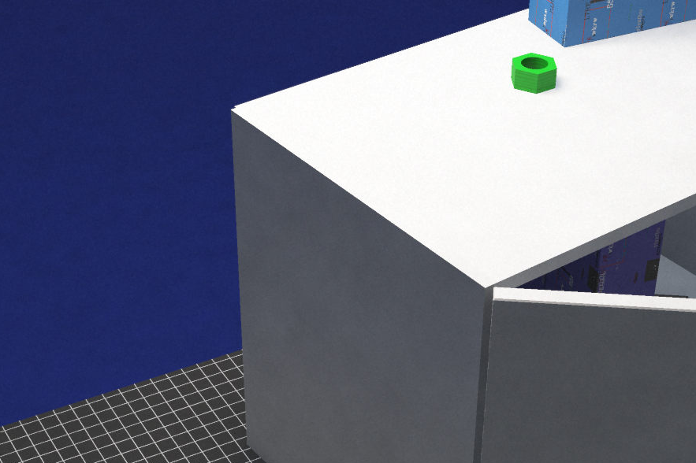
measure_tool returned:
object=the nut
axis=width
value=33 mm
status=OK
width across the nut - 33 mm
